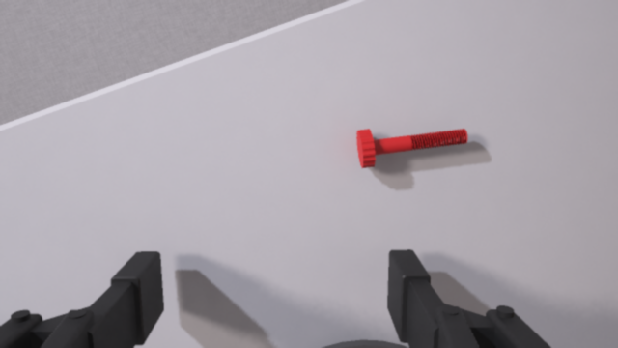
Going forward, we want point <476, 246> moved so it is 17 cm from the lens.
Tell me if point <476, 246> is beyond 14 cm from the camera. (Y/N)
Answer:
Y
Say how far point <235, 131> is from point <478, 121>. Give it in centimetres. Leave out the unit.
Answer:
9
